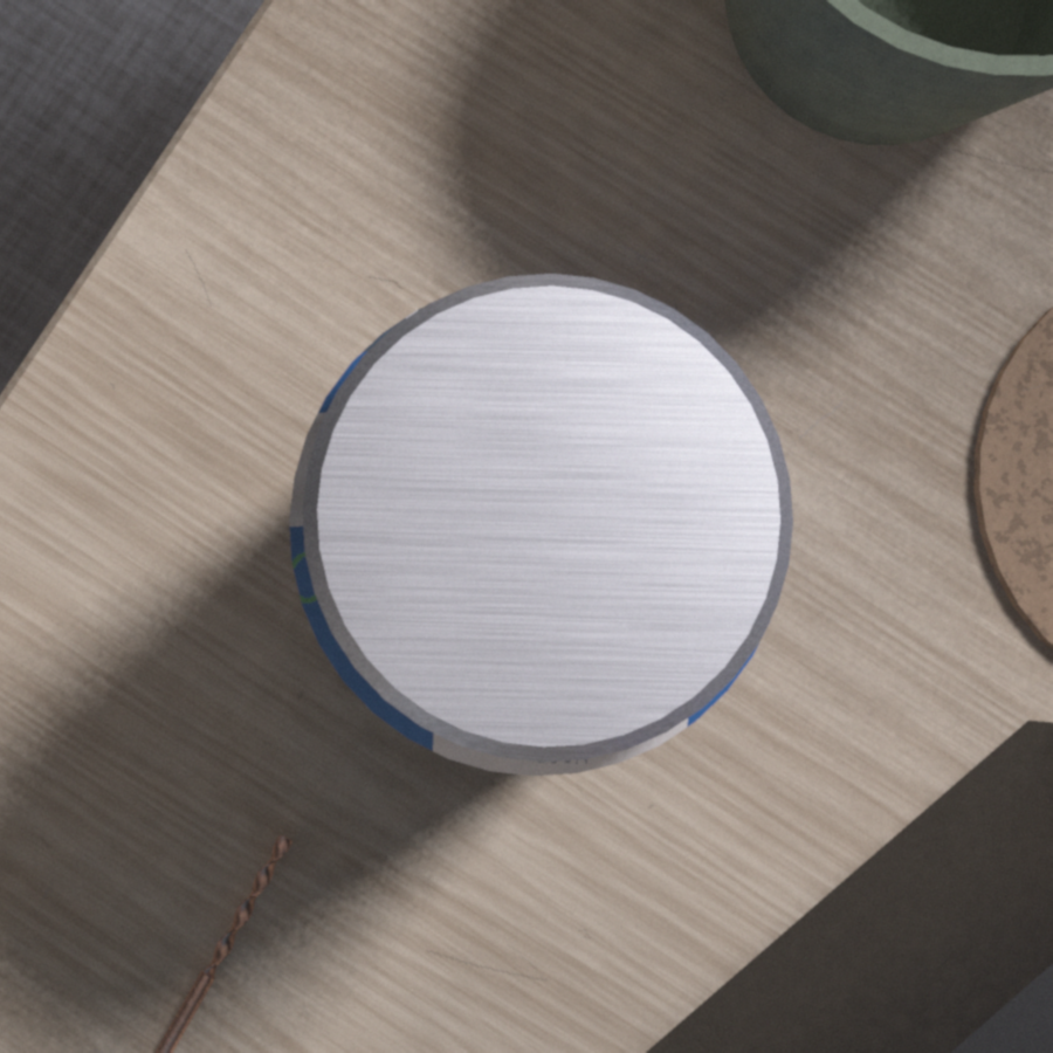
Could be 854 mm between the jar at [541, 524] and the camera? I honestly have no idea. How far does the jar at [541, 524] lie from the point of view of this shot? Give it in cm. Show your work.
Actual size ≈ 6.3 cm
Endpoints: (319, 412), (762, 634)
Apparent size = √((762 - 319)² + (634 - 412)²) = 496 px
Focal length ≈ 2030 px
Depth = focal length · actual size / apparent size = 2030 · 6.3 / 496 = 25.8 cm
